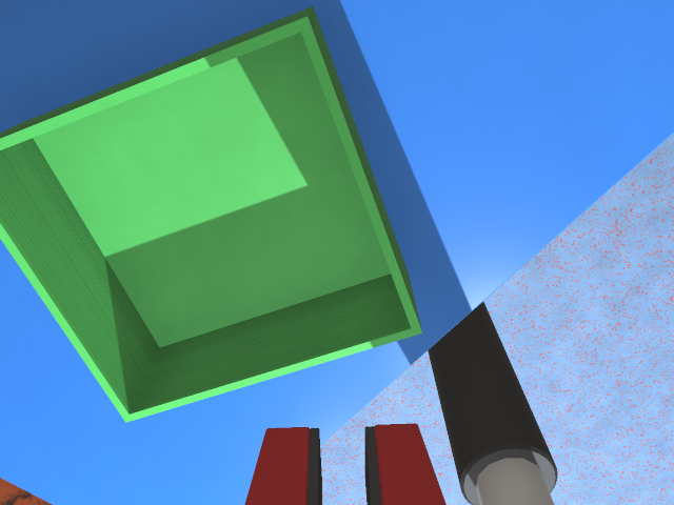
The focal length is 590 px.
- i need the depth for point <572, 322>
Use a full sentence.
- Relative to the camera, point <572, 322> sits at a depth of 123 cm.
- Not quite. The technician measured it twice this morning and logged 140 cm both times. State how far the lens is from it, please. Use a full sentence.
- Seen from the camera, point <572, 322> lies at a depth of 140 cm.
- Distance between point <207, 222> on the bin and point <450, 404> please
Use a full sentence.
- Between point <207, 222> on the bin and point <450, 404>, the distance is 37.4 cm.
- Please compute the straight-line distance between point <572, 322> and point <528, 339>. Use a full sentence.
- Measured in 3D, the distance from point <572, 322> to point <528, 339> is 10.9 cm.
